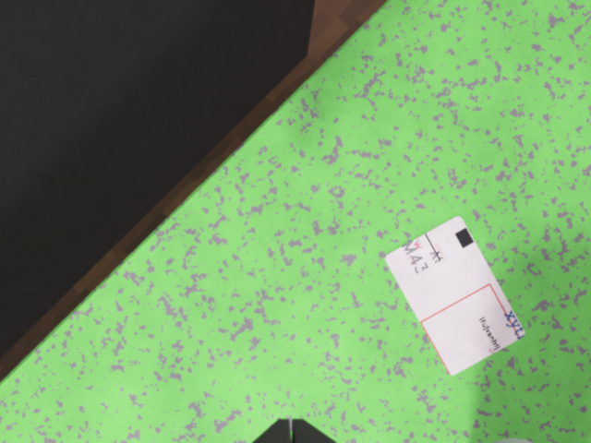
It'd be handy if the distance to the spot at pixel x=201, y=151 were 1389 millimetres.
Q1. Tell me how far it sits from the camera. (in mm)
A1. 1124 millimetres

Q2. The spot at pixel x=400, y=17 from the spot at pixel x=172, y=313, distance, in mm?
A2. 232 millimetres

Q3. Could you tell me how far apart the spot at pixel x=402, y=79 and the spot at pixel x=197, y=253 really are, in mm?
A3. 167 millimetres

